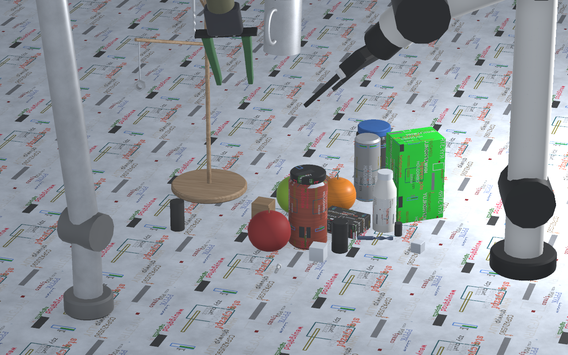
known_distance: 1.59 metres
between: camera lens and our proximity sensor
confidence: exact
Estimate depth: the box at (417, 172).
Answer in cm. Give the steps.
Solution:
Physical size ~ 18.5 cm
Edges: (415, 128), (415, 221)
Apparent size = 221 - 128 = 93 px
Focal length ~ 1960 px
Depth = focal length * physical size / apparent size = 1960 * 18.5 / 93 = 389.9 cm
